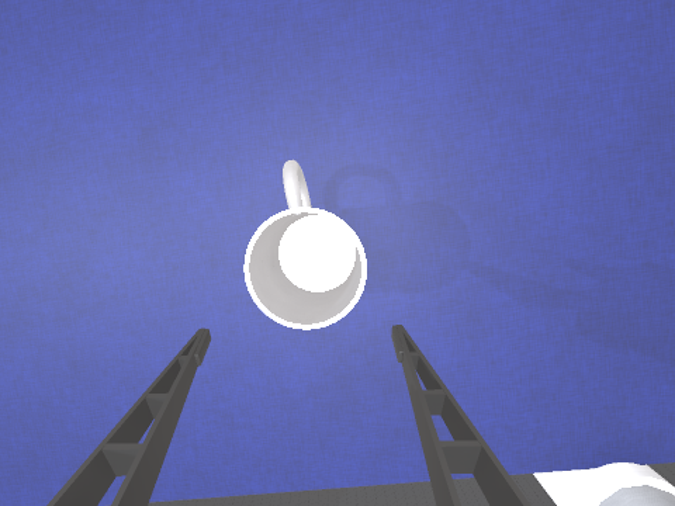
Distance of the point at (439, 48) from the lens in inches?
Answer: 11.7 in
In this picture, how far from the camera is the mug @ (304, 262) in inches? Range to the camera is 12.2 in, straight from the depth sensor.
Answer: 12.2 in
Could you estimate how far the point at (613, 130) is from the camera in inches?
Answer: 11.9 in
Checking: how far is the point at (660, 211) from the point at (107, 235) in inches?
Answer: 19.1 in
